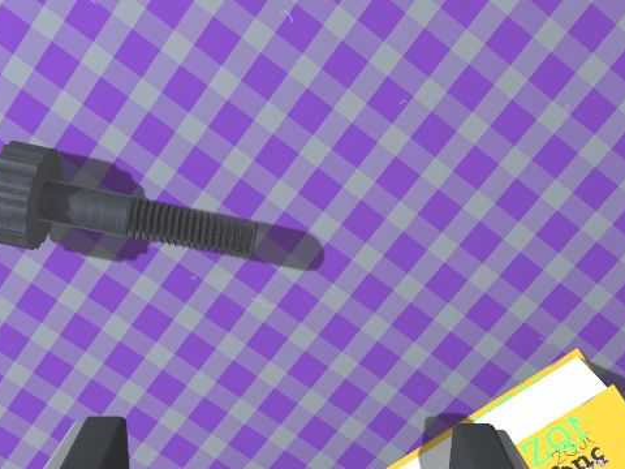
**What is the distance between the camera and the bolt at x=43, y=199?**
17.8cm

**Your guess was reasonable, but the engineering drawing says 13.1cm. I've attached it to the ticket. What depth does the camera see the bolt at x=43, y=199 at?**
13.1cm

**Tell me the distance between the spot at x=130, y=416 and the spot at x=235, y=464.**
2.8cm

